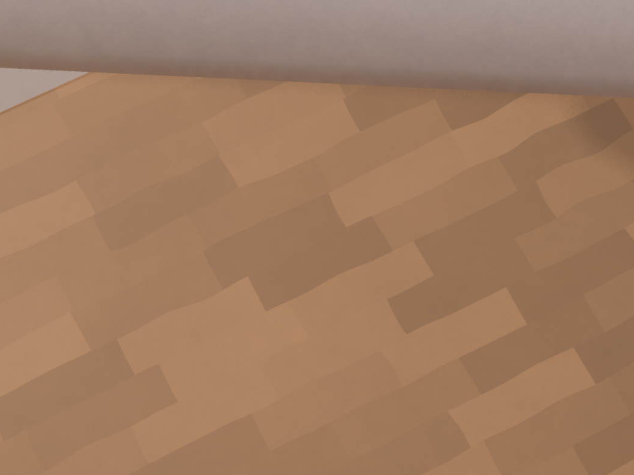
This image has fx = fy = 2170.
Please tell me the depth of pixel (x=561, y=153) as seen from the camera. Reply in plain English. Pixel (x=561, y=153) has a depth from the camera of 821 mm.
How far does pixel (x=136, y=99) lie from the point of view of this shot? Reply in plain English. Pixel (x=136, y=99) sits 822 mm from the camera.
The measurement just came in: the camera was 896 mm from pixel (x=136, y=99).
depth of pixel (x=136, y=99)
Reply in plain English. Pixel (x=136, y=99) has a depth from the camera of 896 mm.
